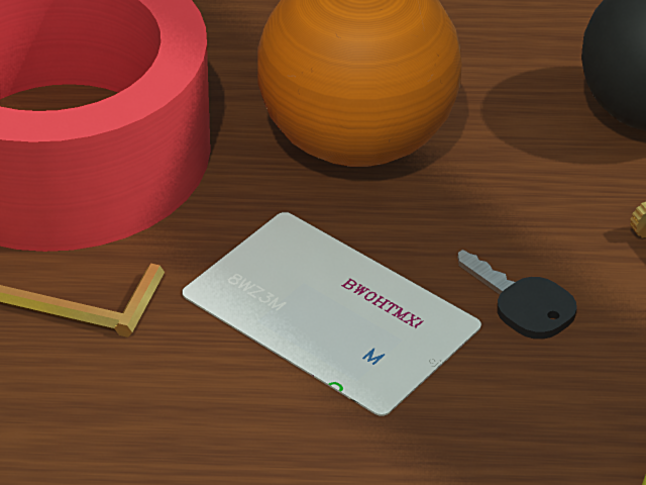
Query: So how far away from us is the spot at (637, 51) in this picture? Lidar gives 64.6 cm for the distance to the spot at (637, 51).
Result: That's 64.6 cm.
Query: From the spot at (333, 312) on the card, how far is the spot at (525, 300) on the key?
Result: I get 6.1 cm.
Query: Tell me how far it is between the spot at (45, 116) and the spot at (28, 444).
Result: It comes to 10.7 cm.
